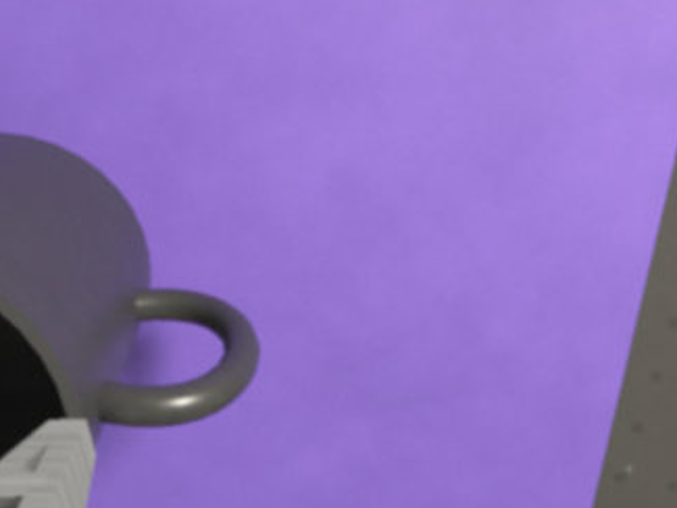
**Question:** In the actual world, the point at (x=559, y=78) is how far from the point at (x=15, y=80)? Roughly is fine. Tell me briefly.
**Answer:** The distance is about 17 centimeters.

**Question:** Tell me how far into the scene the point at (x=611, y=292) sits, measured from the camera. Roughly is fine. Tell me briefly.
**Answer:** The point at (x=611, y=292) sits about 31 centimeters away.

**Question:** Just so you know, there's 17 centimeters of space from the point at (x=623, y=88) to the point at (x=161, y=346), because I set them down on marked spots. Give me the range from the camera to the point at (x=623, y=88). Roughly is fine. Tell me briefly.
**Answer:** The depth is 28 centimeters.

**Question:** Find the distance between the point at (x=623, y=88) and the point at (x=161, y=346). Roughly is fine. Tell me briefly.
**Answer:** It comes to 17 centimeters.

